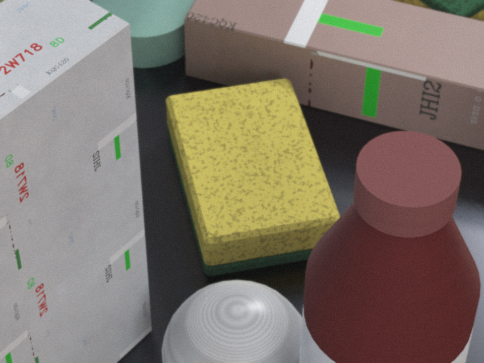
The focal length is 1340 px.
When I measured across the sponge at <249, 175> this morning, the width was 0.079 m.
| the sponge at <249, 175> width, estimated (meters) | 0.079 |
